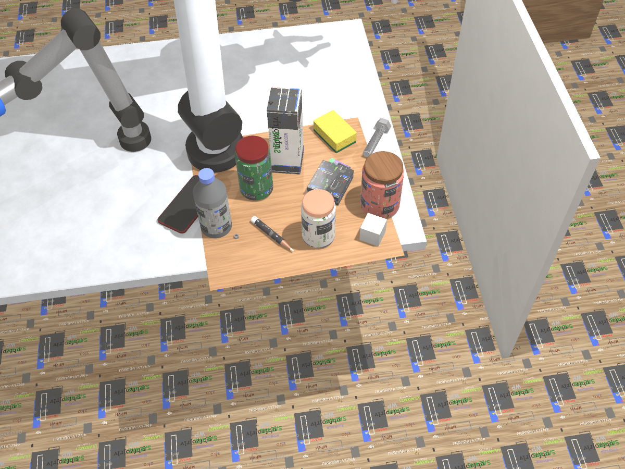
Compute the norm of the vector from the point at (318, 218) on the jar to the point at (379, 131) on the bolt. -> roughly 0.35 m
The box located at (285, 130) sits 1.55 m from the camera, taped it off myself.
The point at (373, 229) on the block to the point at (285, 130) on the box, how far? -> I get 0.28 m.
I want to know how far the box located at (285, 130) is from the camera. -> From what you told me, 1.55 m.
